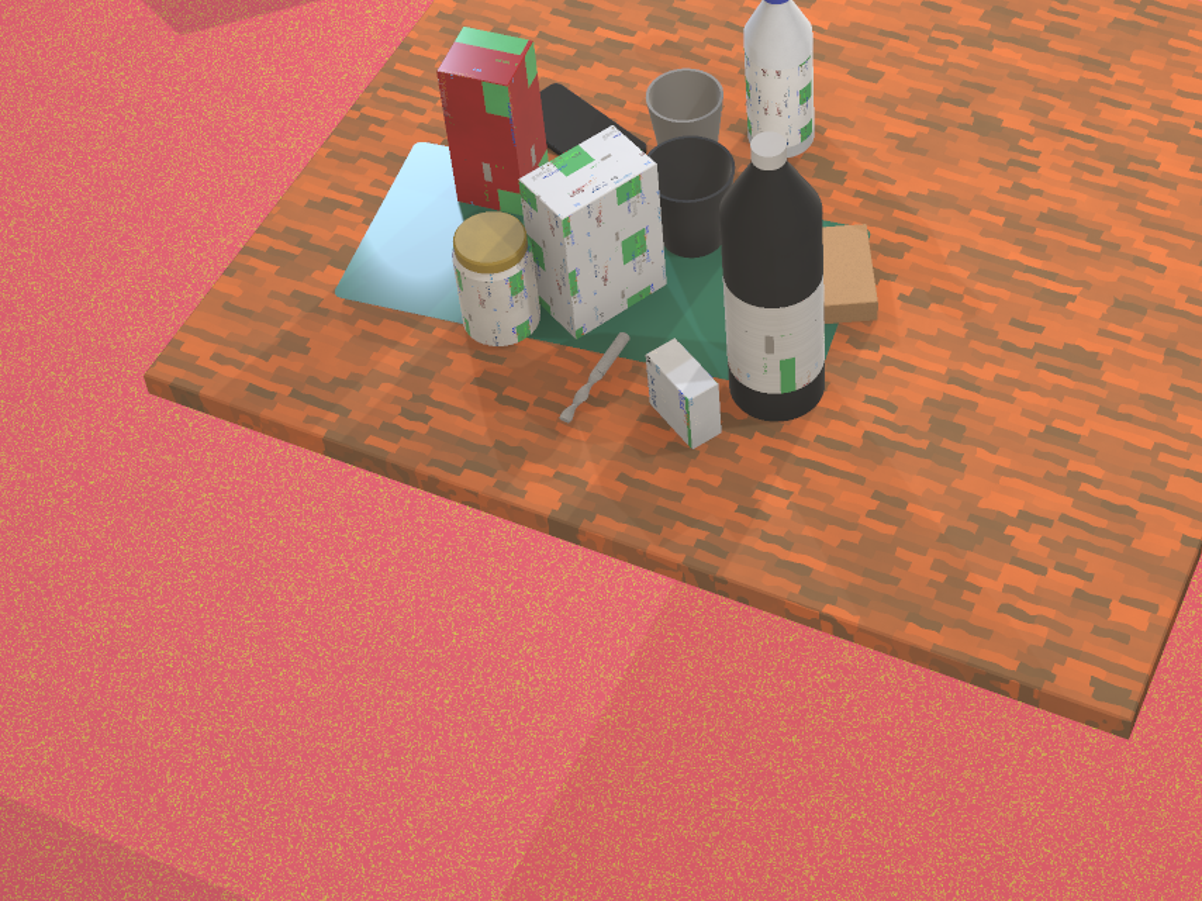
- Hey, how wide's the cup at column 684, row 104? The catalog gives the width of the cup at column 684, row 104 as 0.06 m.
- 0.06 m
